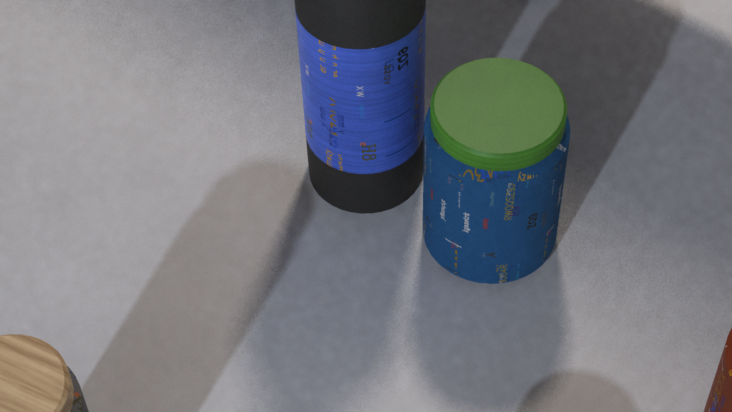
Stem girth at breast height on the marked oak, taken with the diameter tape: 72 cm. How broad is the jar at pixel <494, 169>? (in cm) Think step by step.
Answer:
Distance from the camera ≈ 82.8 cm
Edge pixels: (423, 169), (564, 172)
Span in the image = √((564 - 423)² + (172 - 169)²) = 141 px
Focal length ≈ 1420 px
Actual span = distance from the camera · span in the image / focal length = 82.8 · 141 / 1420 = 8.2 cm
